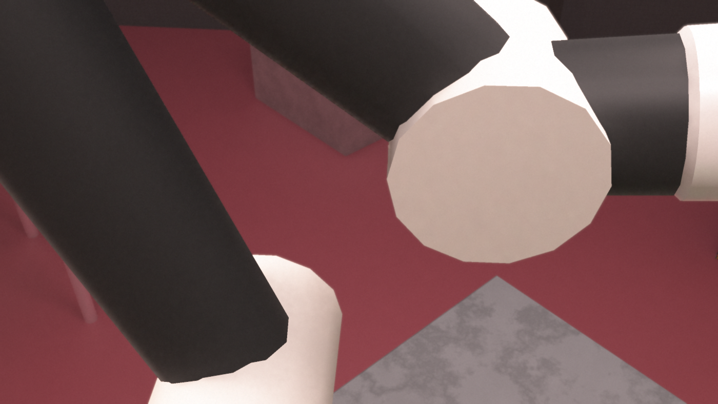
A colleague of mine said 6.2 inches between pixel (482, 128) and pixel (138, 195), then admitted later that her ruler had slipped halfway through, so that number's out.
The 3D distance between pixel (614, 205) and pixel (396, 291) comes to 27.6 inches.
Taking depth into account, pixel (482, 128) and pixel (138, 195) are 4.7 inches apart.
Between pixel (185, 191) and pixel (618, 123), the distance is 6.1 inches.
